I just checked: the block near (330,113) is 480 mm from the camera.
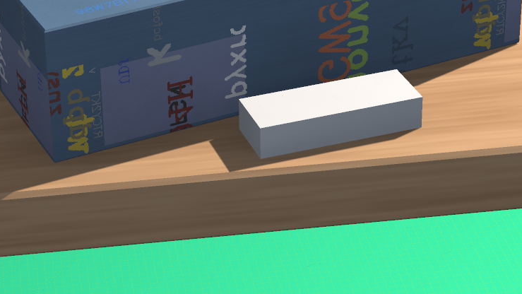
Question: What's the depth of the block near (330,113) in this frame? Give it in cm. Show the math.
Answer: Distance: about 48.0 cm (your figure)
Answer: 48.0 cm
